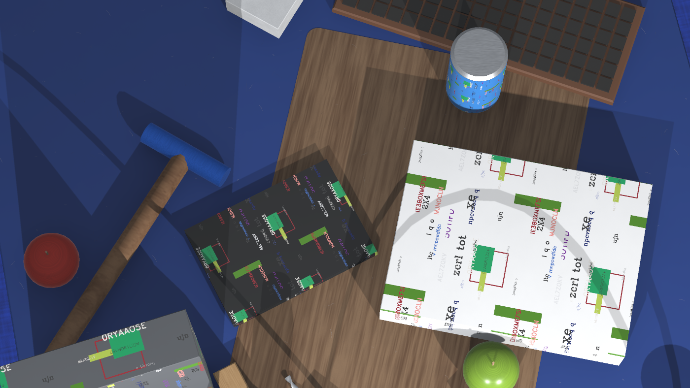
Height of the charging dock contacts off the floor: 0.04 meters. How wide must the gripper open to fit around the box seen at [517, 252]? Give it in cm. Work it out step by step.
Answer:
Depth ≈ 216.7 cm
Endpoints: (396, 228), (637, 275)
Size in the image = sqrt((637 - 396)^2 + (275 - 228)^2) = 246 px
Focal length ≈ 1890 px
Physical size = depth * size in the image / focal length = 216.7 * 246 / 1890 = 28.2 cm
